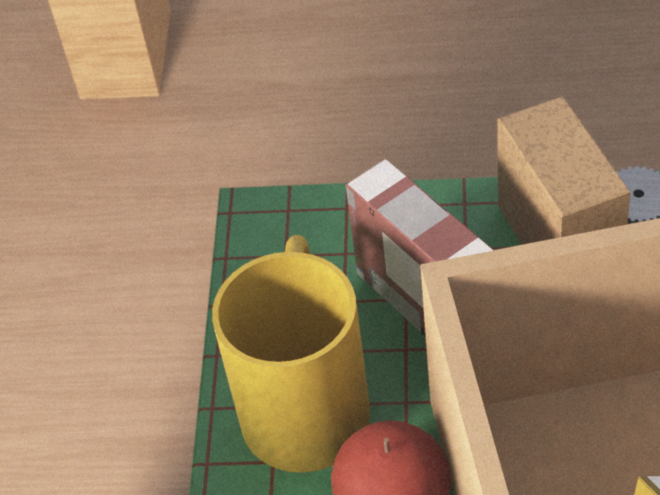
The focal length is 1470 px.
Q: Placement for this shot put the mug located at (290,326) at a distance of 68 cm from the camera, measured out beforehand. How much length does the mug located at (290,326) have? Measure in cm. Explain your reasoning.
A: Depth = 68.0 cm (from the question)
Edge pixels: (269, 254), (325, 467)
Span in the image = √((325 - 269)² + (467 - 254)²) = 220 px
True span = depth · span in the image / focal length = 68.0 · 220 / 1470 = 10.2 cm
